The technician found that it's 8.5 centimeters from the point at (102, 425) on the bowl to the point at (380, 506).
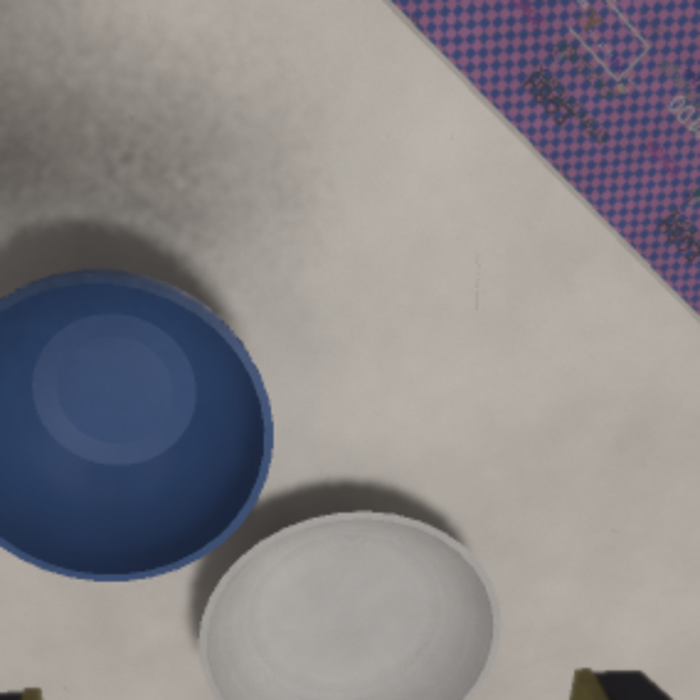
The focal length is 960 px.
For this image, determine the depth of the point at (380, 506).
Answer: 28.2 centimeters.
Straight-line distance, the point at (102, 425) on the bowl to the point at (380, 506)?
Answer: It comes to 8.5 centimeters.
